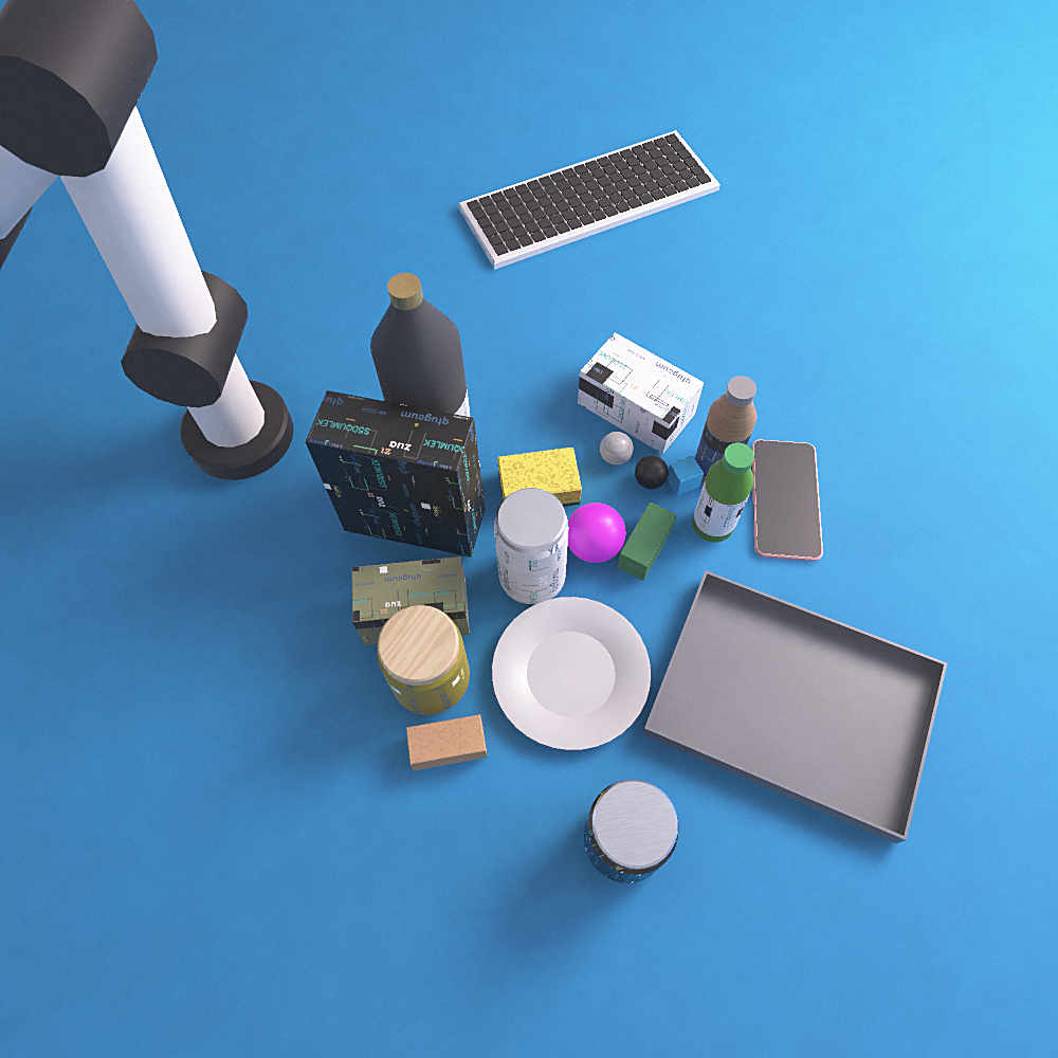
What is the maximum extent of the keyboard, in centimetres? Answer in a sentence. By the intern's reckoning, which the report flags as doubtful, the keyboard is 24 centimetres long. I make the keyboard about 35.5 centimetres.
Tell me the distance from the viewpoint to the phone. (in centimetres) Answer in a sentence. That's 100.6 centimetres.
